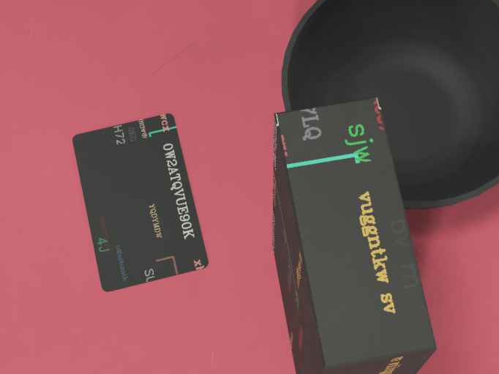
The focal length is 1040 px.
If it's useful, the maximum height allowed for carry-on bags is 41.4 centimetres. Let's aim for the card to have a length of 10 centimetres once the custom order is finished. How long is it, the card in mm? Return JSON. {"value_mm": 85}
